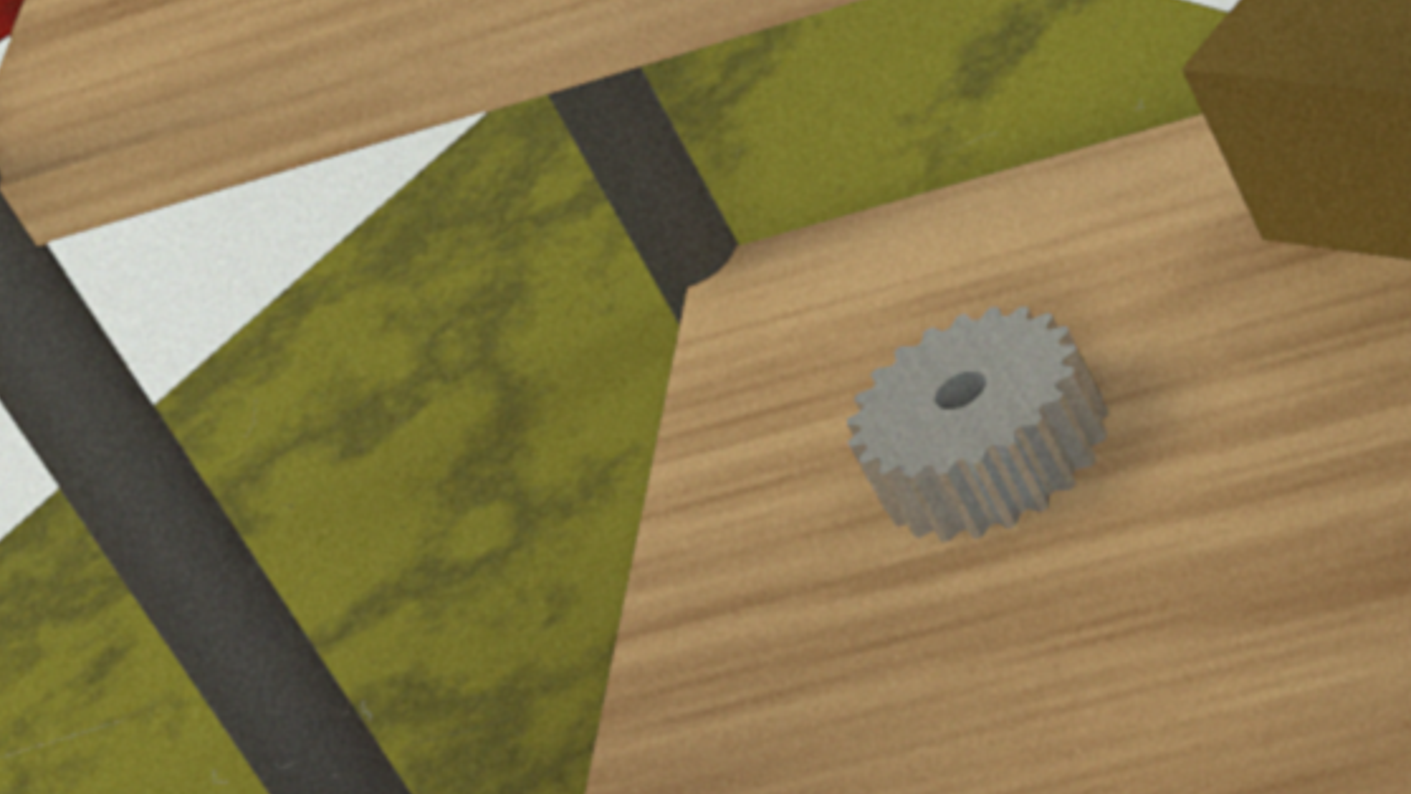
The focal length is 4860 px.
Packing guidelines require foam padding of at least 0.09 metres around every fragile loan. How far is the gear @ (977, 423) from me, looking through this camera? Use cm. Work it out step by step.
Real span ≈ 3.4 cm
Endpoints: (871, 481), (1085, 366)
Apparent span = √((1085 - 871)² + (481 - 366)²) = 243 px
Distance = focal length · real span / apparent span = 4860 · 3.4 / 243 = 68.0 cm
